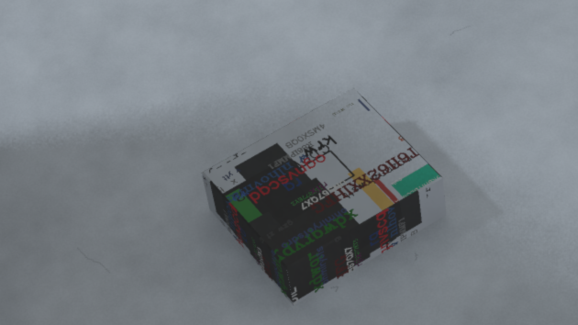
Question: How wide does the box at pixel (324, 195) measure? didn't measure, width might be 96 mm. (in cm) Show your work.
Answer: Depth ≈ 95.7 cm
Endpoints: (239, 243), (408, 143)
Size in the image = √((408 - 239)² + (243 - 143)²) = 196 px
Focal length ≈ 2090 px
True size = depth · size in the image / focal length = 95.7 · 196 / 2090 = 9.0 cm
